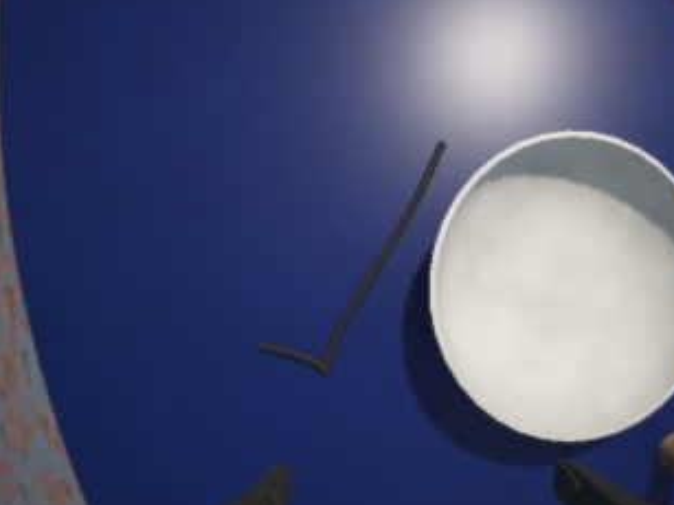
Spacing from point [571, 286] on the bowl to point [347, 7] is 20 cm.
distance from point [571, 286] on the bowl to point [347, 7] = 20 cm
